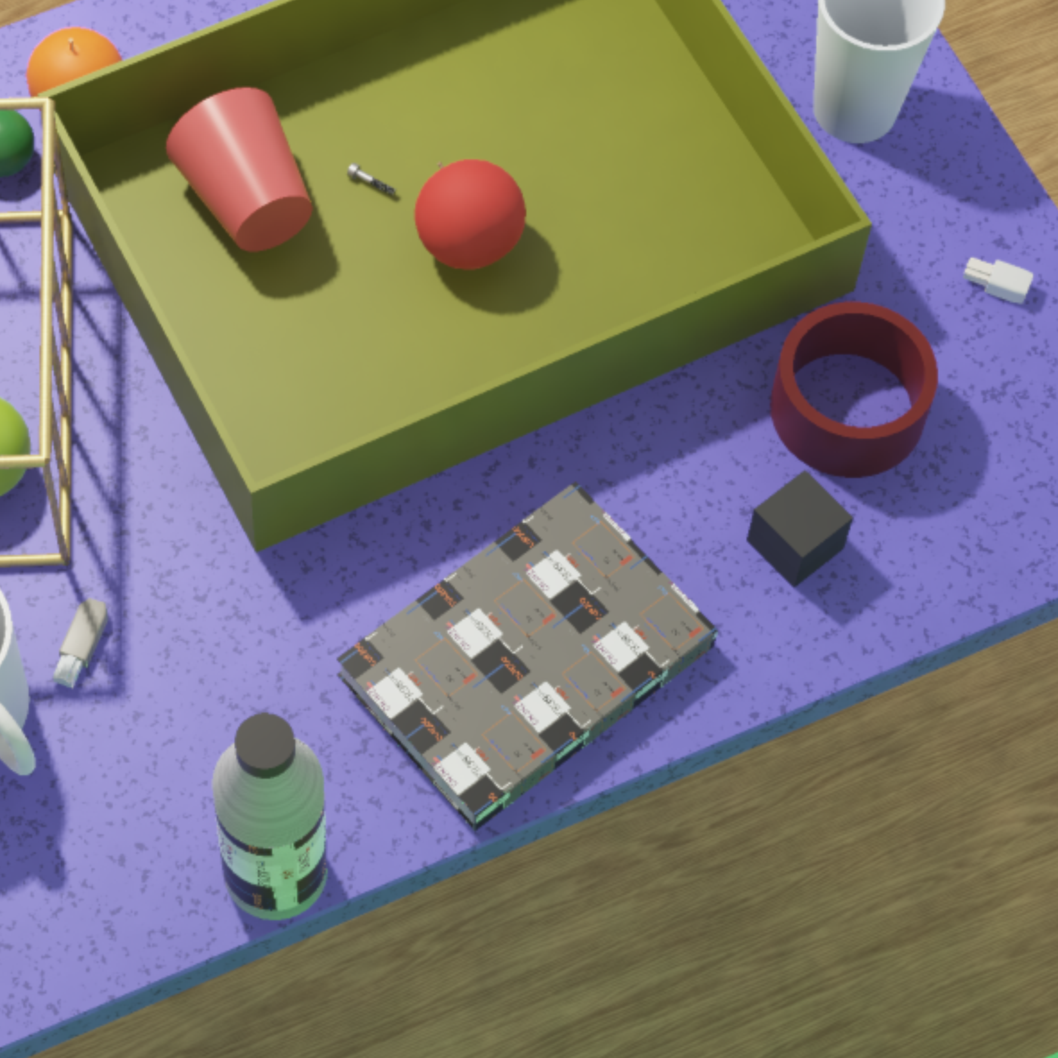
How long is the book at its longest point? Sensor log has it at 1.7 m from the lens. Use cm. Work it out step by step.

Distance: about 170.0 cm, as given
Edge pixels: (402, 747), (648, 557)
Apparent size = sqrt((648 - 402)^2 + (747 - 557)^2) = 311 px
Focal length: about 3040 px
Actual size = distance * apparent size / focal length = 170.0 * 311 / 3040 = 17.4 cm
